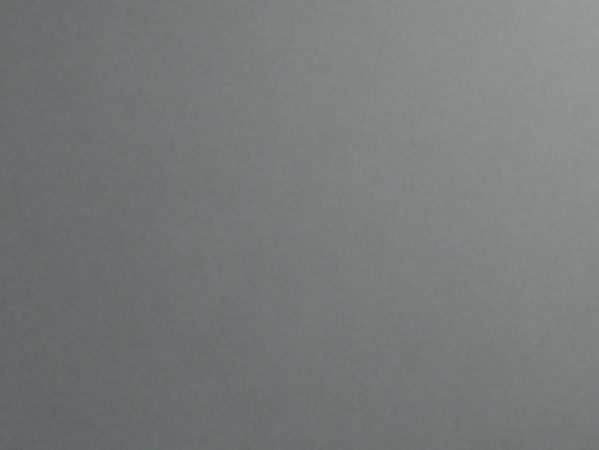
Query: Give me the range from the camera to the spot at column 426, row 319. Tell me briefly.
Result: About 340 millimeters from the camera.
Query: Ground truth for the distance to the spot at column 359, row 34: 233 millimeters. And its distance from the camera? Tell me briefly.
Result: 233 millimeters.
